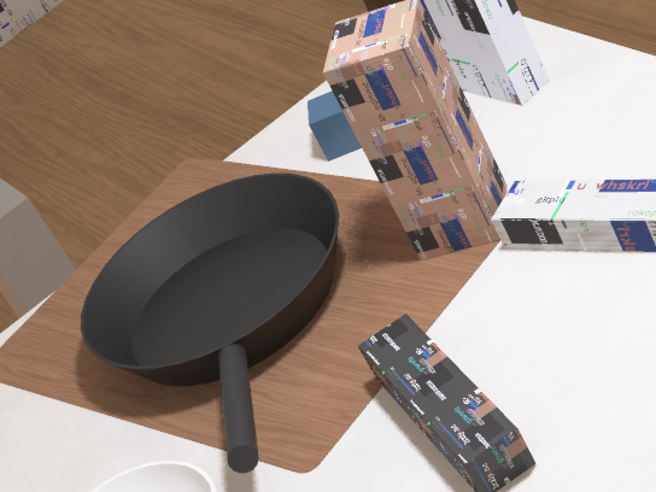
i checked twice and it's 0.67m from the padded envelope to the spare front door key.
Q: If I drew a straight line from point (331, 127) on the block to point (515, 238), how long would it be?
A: 0.28m
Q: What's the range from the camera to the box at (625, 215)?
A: 1.29m
